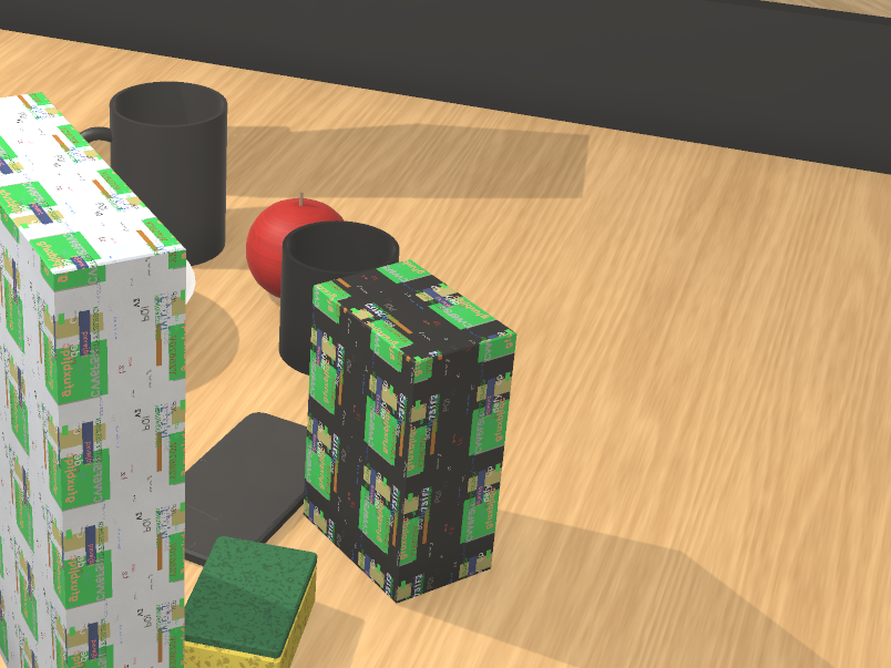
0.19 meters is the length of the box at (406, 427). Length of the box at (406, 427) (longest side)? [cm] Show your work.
Physical size ~ 19.0 cm (from the question)
There's nothing to calculate: the length is 19.0 cm.
